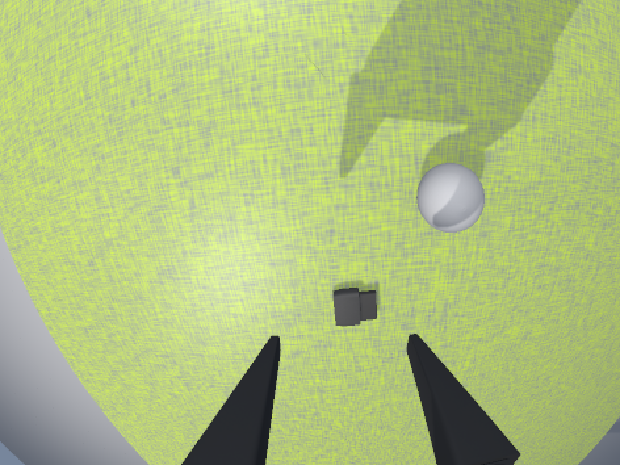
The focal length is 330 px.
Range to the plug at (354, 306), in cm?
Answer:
21.6 cm
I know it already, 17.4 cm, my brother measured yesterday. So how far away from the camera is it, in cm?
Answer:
17.4 cm
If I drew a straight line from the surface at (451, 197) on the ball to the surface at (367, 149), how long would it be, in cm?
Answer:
4.6 cm
